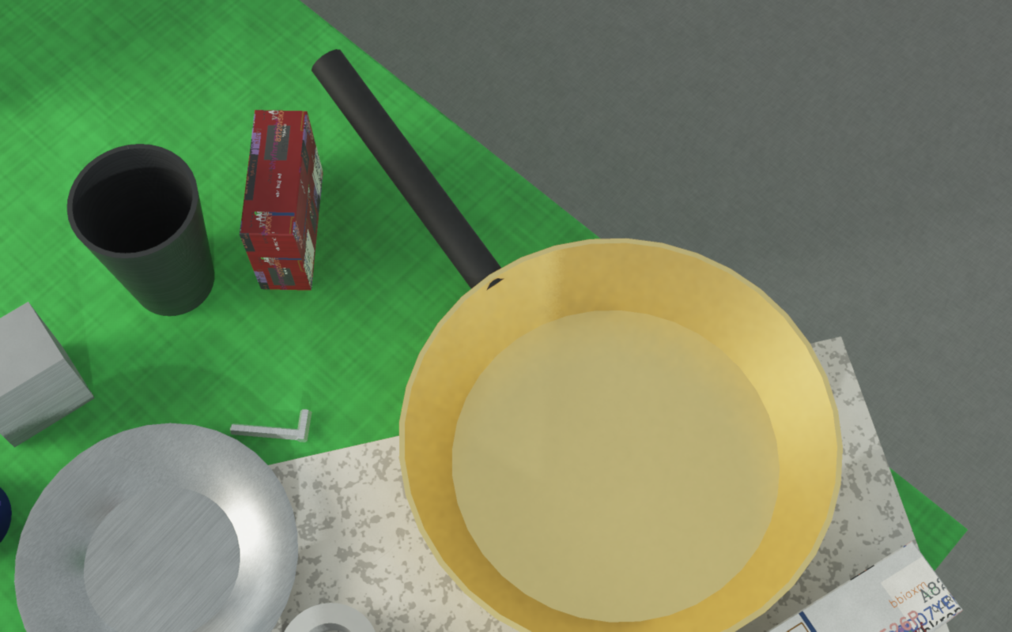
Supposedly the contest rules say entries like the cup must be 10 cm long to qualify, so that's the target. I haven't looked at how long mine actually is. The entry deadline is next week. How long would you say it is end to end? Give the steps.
Distance ≈ 80.0 cm
Endpoints: (93, 159), (213, 285)
Size in the image = √((213 - 93)² + (285 - 159)²) = 174 px
Focal length ≈ 1390 px
Real size = distance × size in the image / focal length = 80.0 × 174 / 1390 = 10.0 cm
